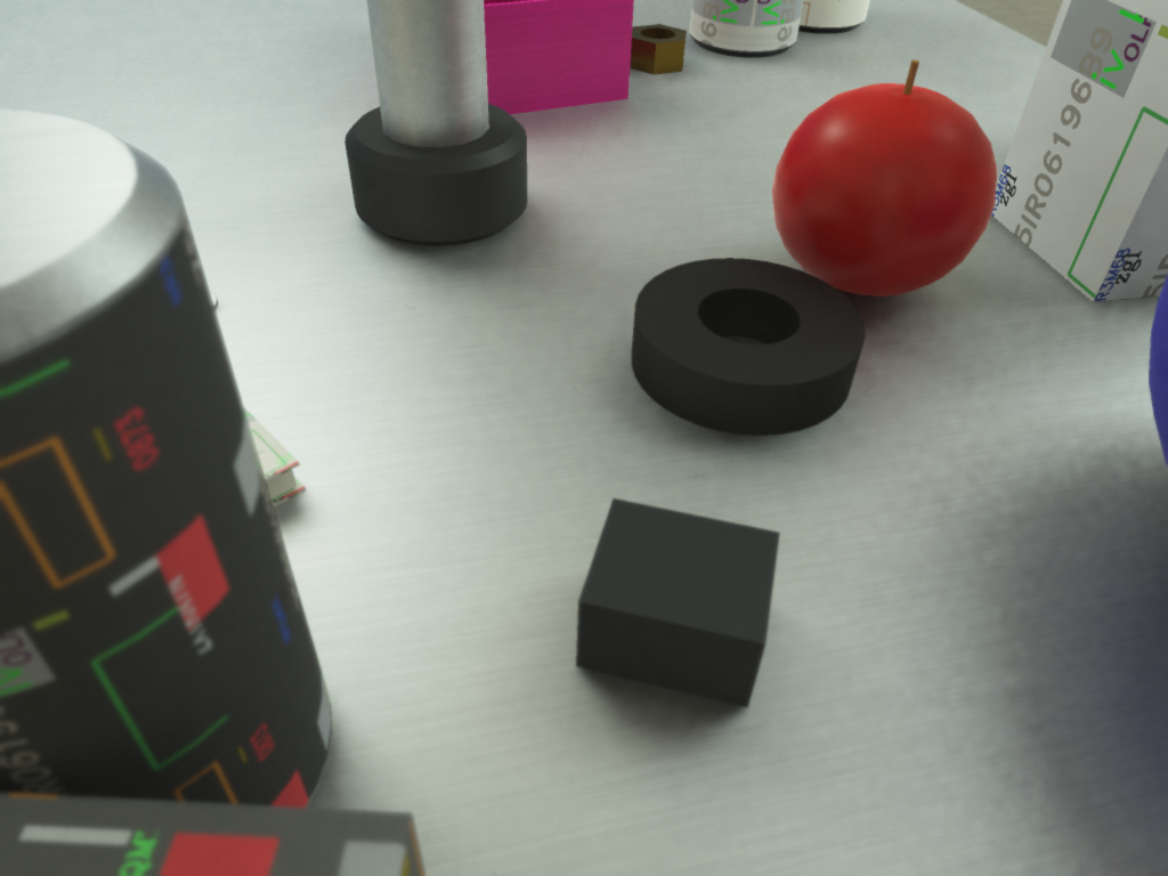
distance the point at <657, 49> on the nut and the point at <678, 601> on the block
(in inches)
15.5 inches.
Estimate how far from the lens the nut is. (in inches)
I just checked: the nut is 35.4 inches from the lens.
35.4 inches.
